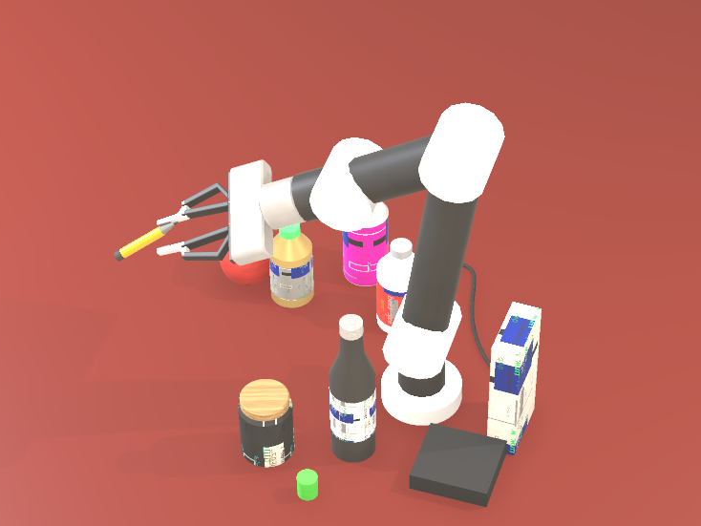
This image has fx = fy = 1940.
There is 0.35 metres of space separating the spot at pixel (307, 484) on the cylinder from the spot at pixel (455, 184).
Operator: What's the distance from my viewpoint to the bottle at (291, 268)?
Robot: approx. 2.09 metres
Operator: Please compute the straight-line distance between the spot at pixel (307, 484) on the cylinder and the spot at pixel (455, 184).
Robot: 0.35 metres
